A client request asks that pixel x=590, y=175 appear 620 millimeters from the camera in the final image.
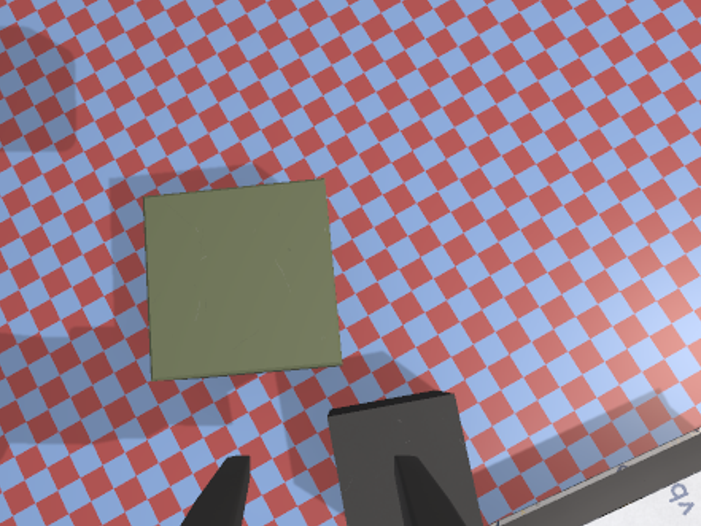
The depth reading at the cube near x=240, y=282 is 168 millimeters.
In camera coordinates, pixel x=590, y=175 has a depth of 228 millimeters.
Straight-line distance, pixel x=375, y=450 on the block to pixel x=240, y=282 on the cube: 61 millimeters.
